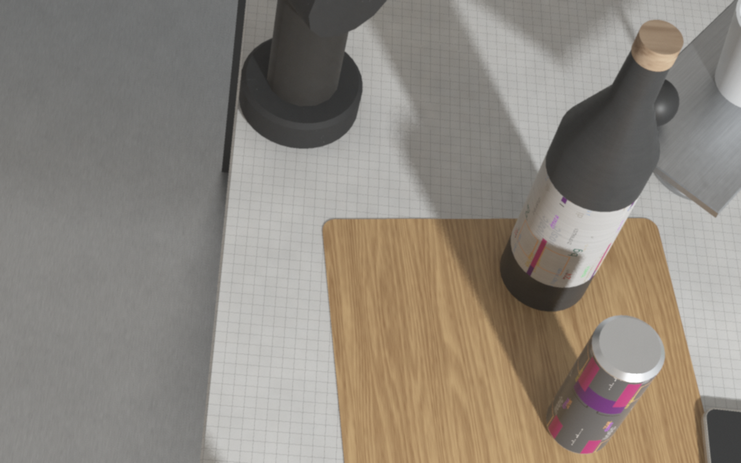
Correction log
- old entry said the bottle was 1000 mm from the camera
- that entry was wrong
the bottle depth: 955 mm
